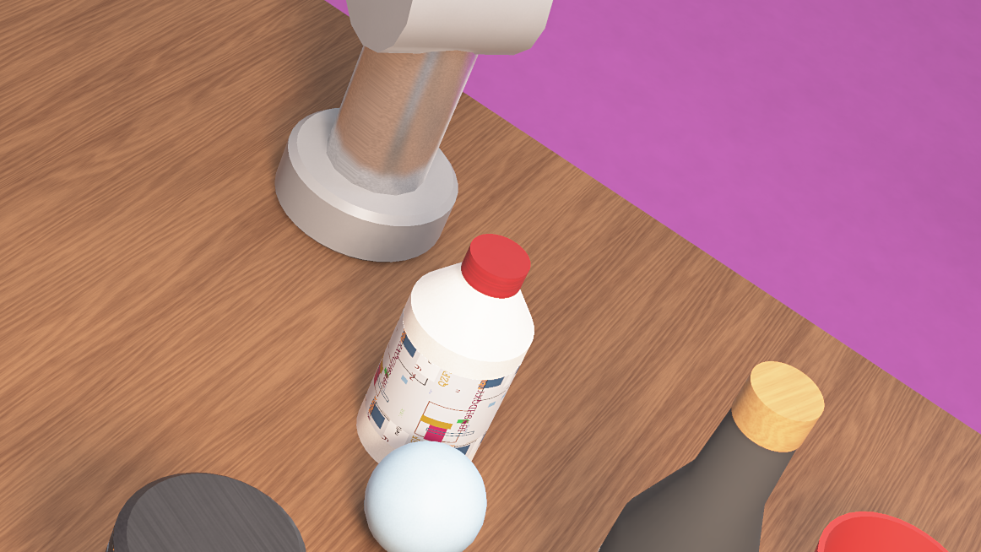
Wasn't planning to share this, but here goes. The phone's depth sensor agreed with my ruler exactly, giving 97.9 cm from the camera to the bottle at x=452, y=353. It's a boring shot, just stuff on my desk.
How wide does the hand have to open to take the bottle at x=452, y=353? 7 cm
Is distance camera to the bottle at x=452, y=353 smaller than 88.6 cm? No.
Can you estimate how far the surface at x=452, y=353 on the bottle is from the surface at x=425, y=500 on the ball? It comes to 8 cm.
